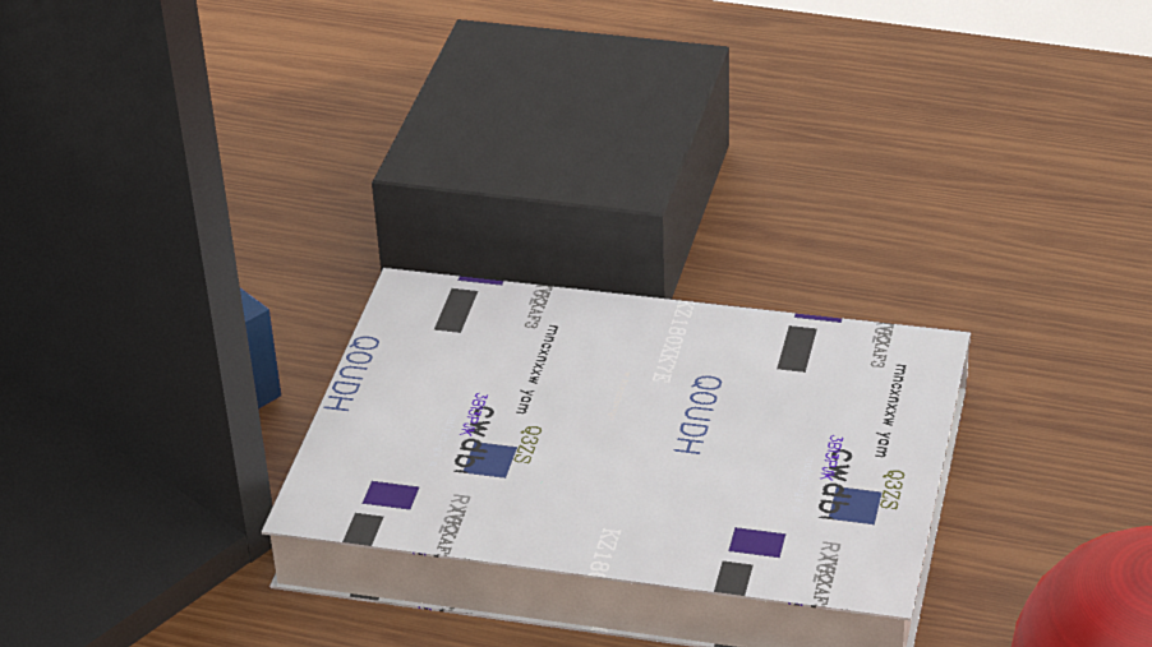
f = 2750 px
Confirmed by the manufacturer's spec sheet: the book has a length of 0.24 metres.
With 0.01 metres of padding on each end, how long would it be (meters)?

0.26 metres

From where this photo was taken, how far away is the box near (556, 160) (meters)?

1.13 metres

